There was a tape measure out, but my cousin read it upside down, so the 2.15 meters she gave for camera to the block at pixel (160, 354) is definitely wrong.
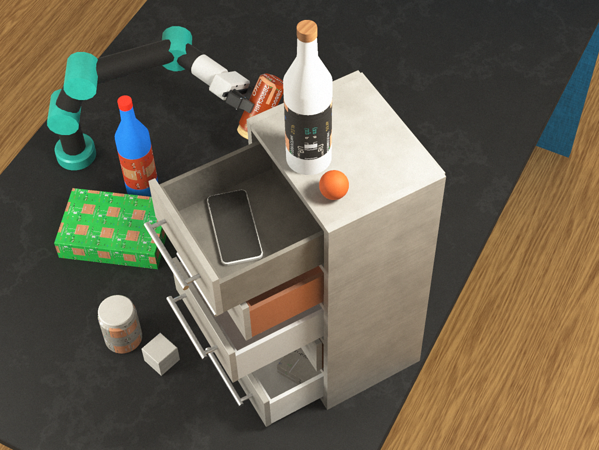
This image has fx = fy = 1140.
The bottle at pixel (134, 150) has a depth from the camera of 2.51 meters.
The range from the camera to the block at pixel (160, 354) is 2.35 meters.
